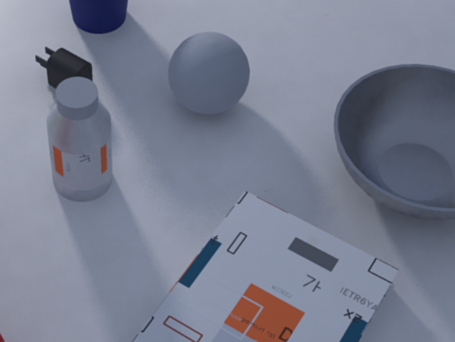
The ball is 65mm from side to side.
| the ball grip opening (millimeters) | 65 |
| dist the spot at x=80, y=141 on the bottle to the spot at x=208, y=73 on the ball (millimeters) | 128 |
